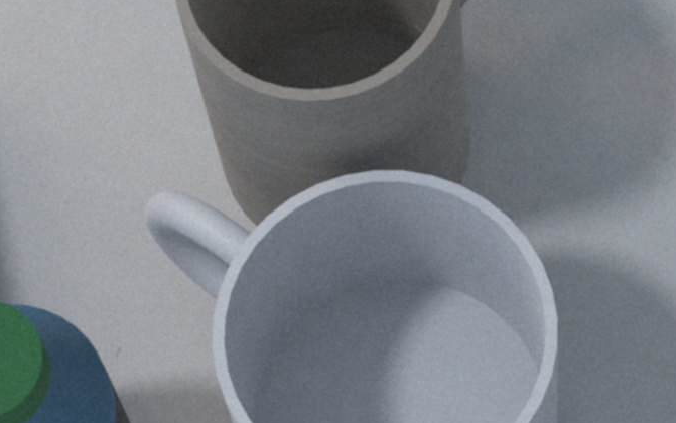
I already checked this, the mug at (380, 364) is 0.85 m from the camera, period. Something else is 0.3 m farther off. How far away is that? 1.15 m
